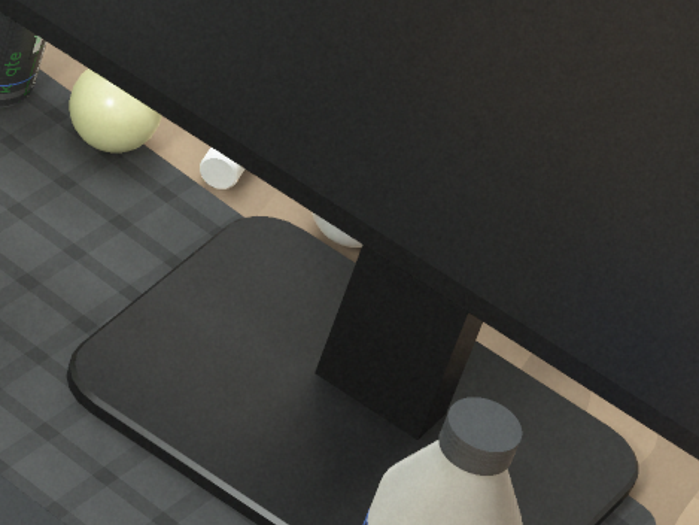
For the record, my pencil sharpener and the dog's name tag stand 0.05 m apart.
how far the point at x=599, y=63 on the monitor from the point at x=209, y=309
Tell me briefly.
About 0.26 m, straight-line.
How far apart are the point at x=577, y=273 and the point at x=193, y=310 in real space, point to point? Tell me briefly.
roughly 0.21 m
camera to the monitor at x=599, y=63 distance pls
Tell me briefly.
Approximately 1.72 m.
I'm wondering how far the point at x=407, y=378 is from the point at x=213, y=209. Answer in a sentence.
The distance is about 0.16 m.
